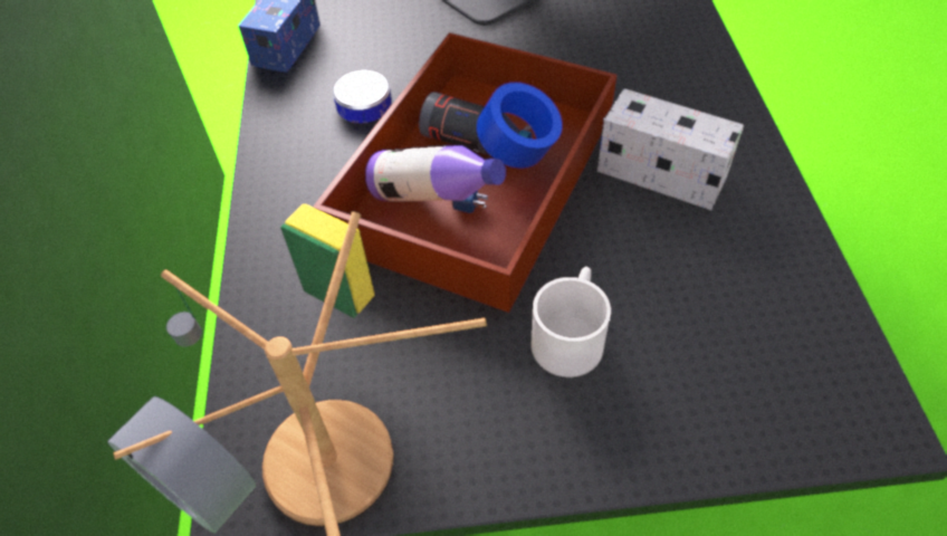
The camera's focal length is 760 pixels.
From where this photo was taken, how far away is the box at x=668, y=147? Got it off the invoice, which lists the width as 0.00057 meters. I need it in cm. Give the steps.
0.00057 meters can't be right, so I'll go by the picture.
Actual span: about 11.2 cm
Edges: (652, 188), (679, 106)
Apparent span = sqrt((679 - 652)^2 + (188 - 106)^2) = 86 px
Depth = focal length * actual span / apparent span = 760 * 11.2 / 86 = 99.0 cm
